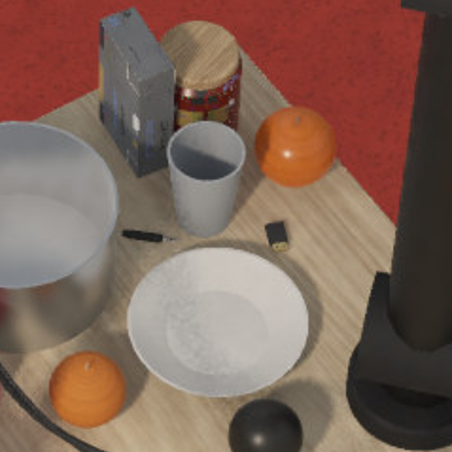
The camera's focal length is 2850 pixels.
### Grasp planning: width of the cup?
approx. 0.07 m

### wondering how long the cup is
approx. 0.11 m

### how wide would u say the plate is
approx. 0.17 m

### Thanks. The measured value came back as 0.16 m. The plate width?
0.16 m

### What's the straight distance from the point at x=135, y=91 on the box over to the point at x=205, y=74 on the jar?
approx. 0.07 m

